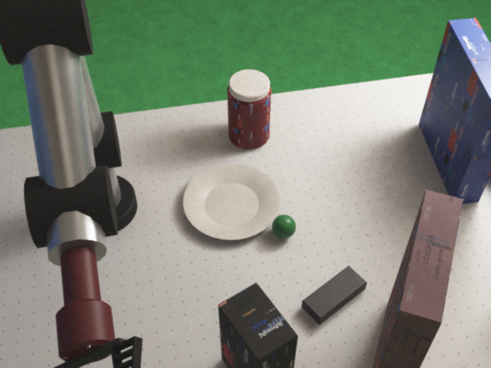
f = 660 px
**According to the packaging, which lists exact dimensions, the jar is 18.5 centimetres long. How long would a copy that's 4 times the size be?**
Going by the figure you gave, it's 74 centimetres.

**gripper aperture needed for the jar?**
9.4 centimetres

